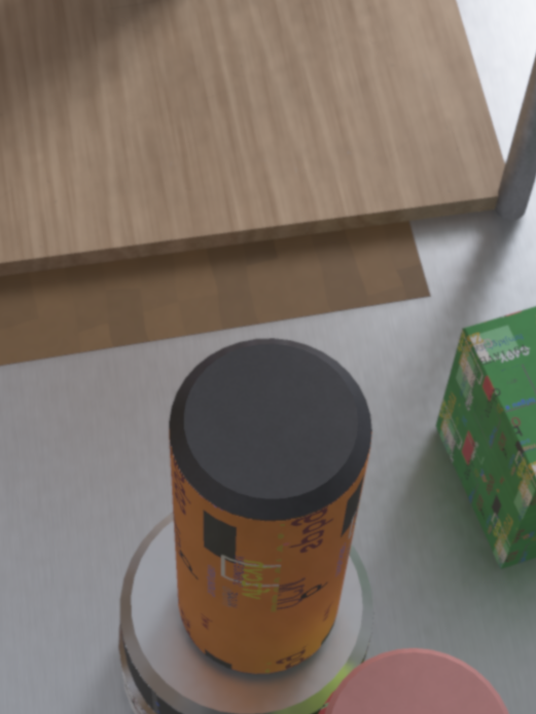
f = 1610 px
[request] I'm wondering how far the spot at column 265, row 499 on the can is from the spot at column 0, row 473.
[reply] ~24.8 cm
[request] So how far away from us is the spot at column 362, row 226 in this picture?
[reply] It's roughly 68.8 cm from the lens.
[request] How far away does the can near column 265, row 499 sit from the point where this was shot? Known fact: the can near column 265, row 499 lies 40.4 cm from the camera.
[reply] The depth is 40.4 cm.
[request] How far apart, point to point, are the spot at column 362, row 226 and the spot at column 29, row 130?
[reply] I get 15 cm.
